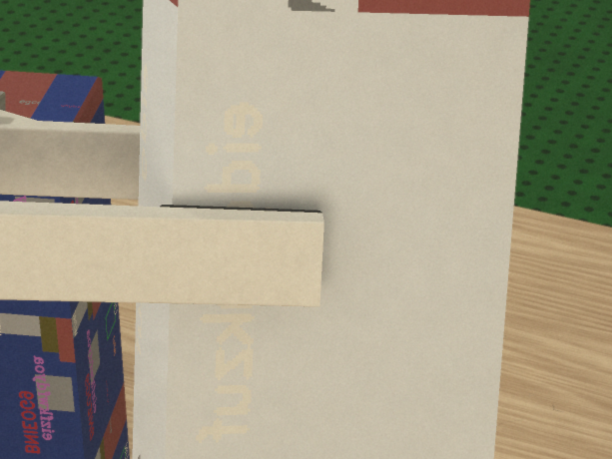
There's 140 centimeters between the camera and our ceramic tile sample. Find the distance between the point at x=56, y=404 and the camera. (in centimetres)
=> 37 centimeters
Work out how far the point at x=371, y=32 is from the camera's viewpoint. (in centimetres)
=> 19 centimeters
